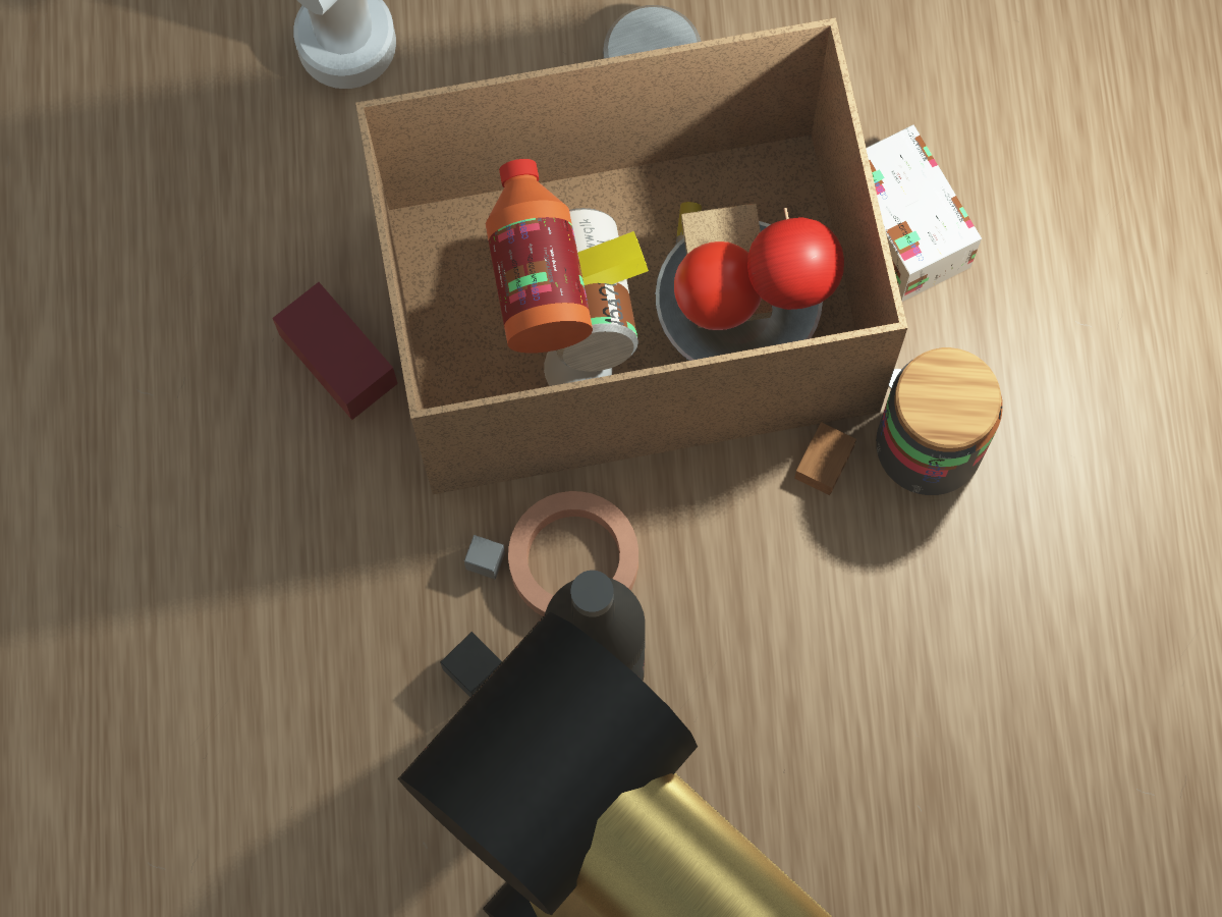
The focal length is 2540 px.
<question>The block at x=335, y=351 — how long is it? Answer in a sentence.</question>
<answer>The longest visible dimension of the block at x=335, y=351 is 0.11 metres.</answer>
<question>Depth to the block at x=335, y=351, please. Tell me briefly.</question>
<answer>The depth of the block at x=335, y=351 is 2.1 metres.</answer>
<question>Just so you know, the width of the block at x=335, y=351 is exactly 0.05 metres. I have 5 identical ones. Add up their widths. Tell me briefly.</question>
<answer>That would be 0.25 metres.</answer>
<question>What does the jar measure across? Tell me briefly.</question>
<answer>For the jar, the width is 0.08 metres.</answer>
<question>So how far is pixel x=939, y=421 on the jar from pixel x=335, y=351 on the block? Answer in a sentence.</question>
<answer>The 3D distance between pixel x=939, y=421 on the jar and pixel x=335, y=351 on the block comes to 0.46 metres.</answer>
